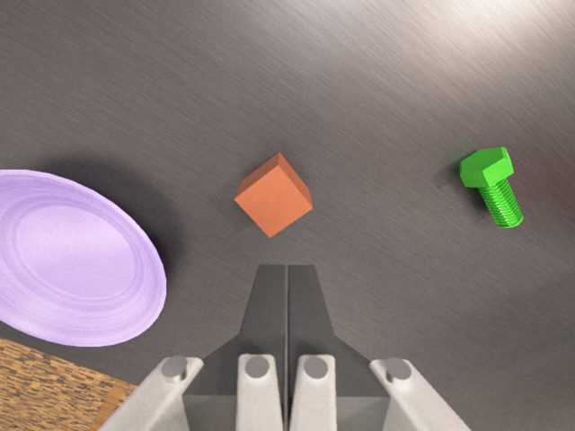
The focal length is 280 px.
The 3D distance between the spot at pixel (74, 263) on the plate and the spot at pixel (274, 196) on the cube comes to 170mm.
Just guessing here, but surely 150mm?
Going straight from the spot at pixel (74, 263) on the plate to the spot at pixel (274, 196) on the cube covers 170mm.
